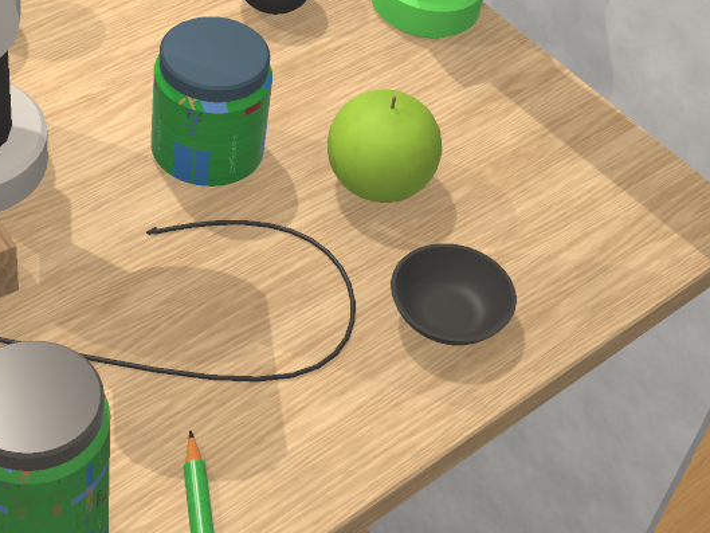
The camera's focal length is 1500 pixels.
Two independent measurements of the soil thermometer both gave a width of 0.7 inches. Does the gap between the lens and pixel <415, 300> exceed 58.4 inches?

no

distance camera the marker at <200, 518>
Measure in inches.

34.7

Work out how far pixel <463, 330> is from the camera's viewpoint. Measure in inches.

39.8

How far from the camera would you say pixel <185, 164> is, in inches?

41.4

